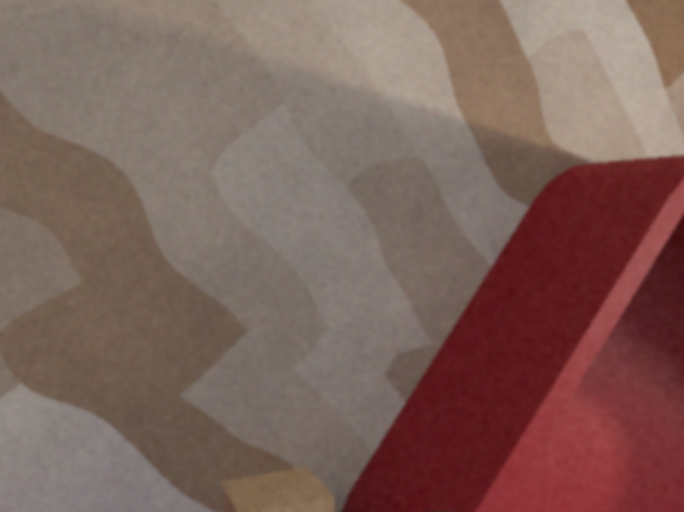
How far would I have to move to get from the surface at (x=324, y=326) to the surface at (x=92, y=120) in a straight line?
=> about 9.3 cm
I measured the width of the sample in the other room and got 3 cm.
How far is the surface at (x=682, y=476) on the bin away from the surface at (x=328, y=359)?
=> about 18.5 cm
